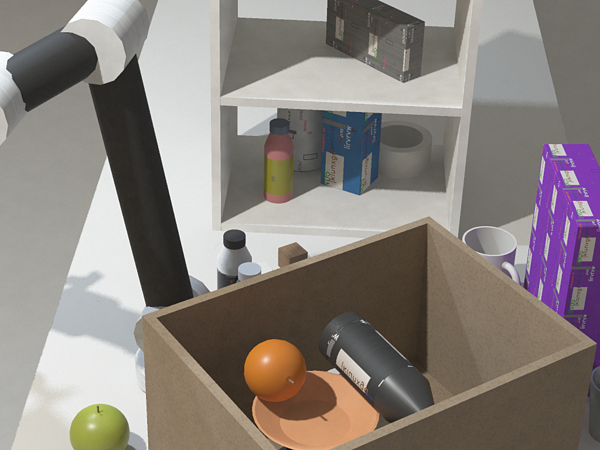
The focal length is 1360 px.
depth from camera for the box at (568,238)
Approximately 5.4 feet.
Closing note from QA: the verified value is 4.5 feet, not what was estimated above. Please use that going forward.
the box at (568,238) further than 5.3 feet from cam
No.
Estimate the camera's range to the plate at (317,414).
Approximately 4.2 feet.
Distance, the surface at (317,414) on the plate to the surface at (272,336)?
Approximately 0.4 feet.
